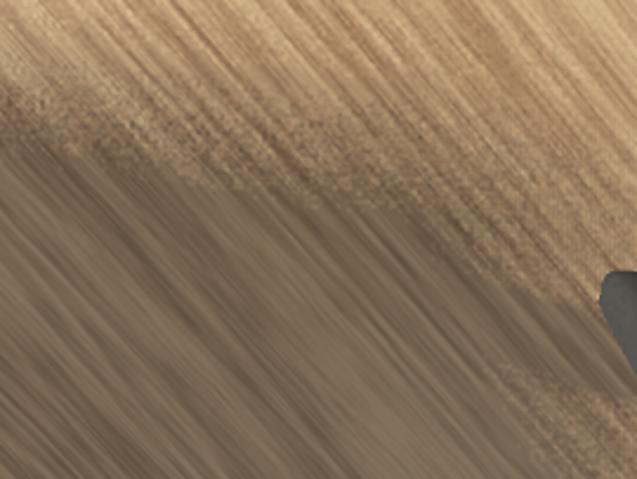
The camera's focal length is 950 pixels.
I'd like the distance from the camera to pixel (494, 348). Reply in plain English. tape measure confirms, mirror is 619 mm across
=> Around 155 mm.
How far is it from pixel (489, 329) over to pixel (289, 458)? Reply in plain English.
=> It's about 39 mm.
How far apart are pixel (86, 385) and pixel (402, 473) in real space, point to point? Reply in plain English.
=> roughly 54 mm
